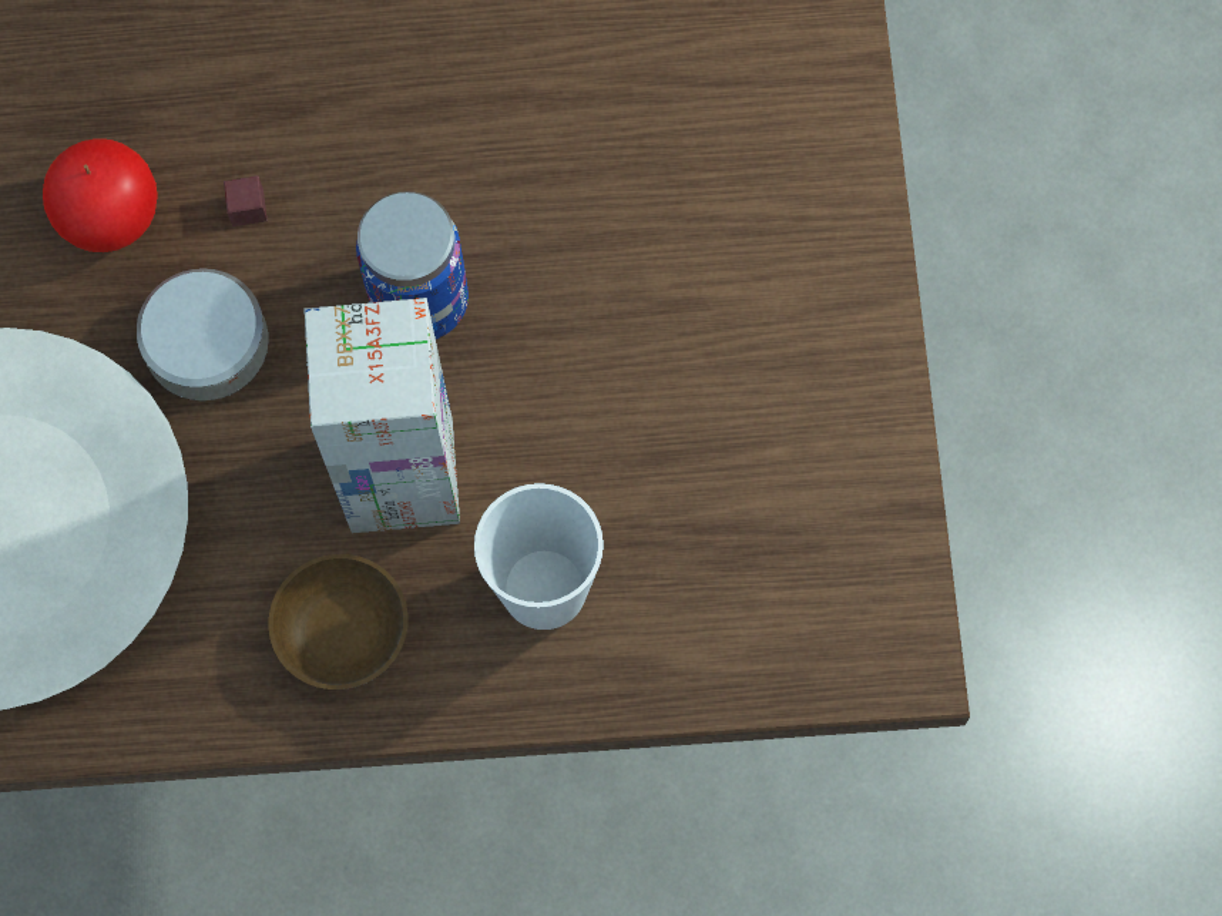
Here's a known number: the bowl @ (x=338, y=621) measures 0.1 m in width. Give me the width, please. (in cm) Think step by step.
Actual size = 10.0 cm (from the question)
Answer: 10.0 cm
